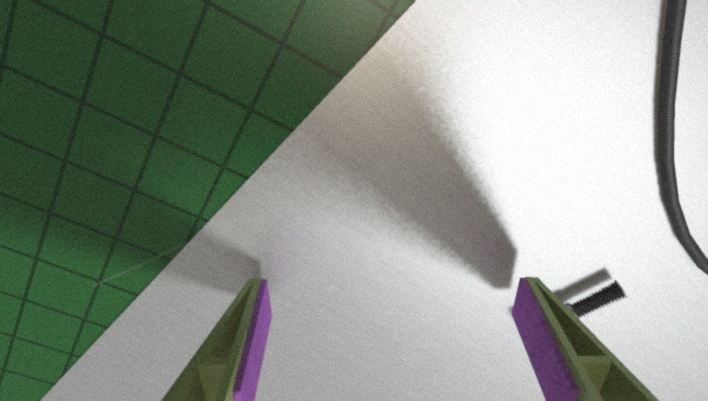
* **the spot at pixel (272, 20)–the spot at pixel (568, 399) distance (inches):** 4
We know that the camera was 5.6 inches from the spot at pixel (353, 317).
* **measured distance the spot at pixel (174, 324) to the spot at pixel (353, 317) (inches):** 2.1
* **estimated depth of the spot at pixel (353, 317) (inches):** 5.6
